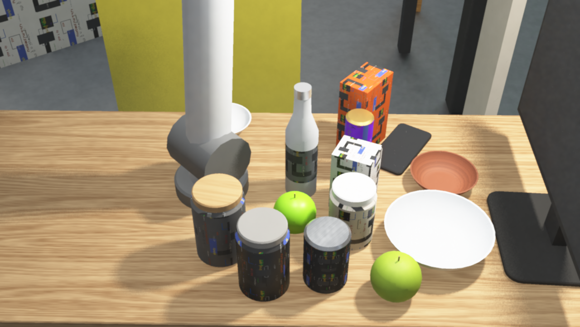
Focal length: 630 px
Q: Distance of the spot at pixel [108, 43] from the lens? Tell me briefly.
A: The distance between the lens and the spot at pixel [108, 43] is 224.1 cm.
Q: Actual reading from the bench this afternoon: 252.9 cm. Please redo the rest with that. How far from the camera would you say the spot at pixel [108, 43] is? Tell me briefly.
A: The spot at pixel [108, 43] sits 252.9 cm from the camera.
